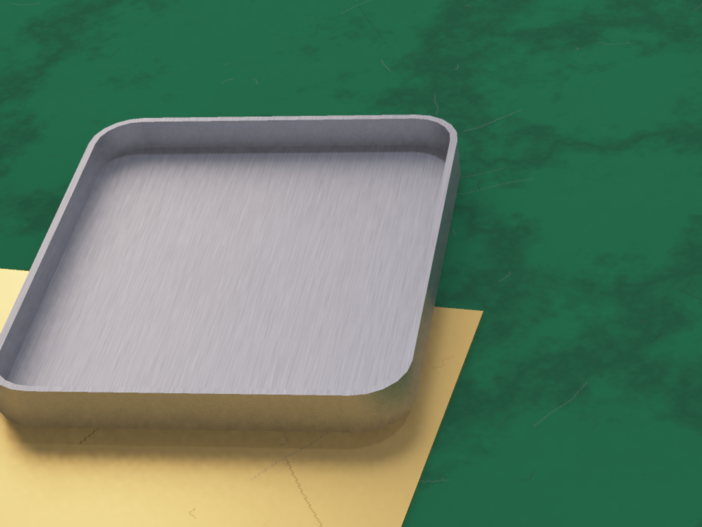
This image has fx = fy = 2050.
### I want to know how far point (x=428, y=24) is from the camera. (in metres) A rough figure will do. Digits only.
0.77

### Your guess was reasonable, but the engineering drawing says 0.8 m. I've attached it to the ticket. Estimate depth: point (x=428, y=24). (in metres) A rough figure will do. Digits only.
0.8

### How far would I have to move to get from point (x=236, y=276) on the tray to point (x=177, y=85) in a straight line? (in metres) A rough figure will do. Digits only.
0.14

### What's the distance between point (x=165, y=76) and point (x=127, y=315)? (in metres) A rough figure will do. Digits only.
0.16

